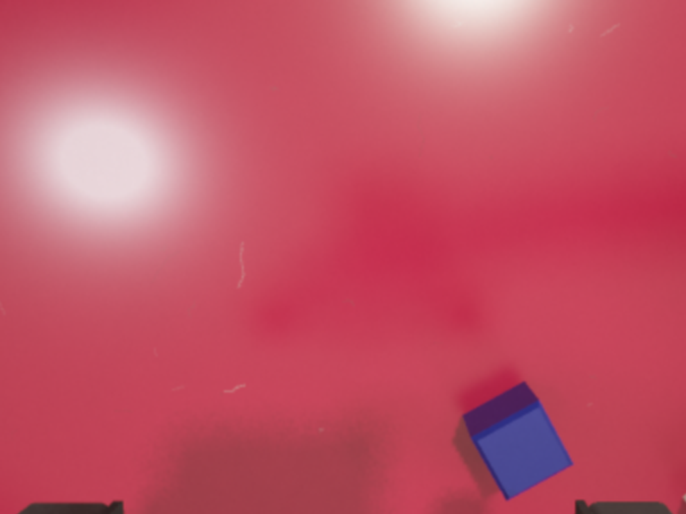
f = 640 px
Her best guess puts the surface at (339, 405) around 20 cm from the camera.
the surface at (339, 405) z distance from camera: 19.6 cm
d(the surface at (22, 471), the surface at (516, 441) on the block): 14.8 cm
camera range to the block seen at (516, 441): 17.1 cm
